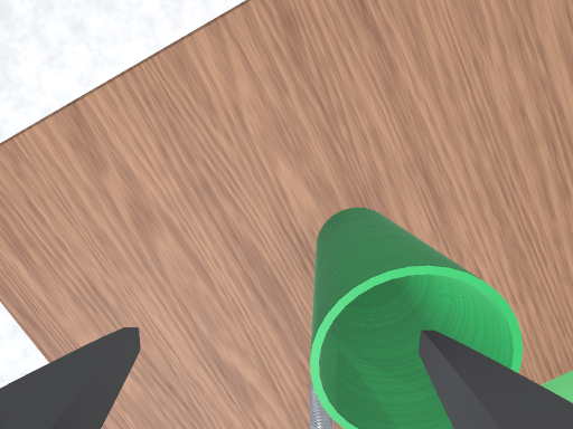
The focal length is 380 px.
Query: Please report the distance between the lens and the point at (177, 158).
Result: ~22.4 cm
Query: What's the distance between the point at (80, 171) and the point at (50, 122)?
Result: ~3.1 cm
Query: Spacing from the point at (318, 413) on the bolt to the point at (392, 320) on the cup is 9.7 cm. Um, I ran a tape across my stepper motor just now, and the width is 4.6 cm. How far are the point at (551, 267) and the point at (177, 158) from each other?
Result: ~24.2 cm
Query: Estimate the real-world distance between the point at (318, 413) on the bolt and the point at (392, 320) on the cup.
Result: 9.7 cm
